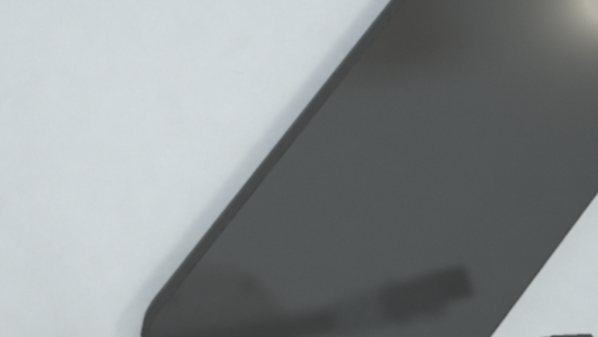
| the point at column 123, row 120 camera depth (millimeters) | 132 |
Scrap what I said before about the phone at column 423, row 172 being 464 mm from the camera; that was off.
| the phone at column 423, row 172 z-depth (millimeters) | 139 |
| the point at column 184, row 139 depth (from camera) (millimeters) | 135 |
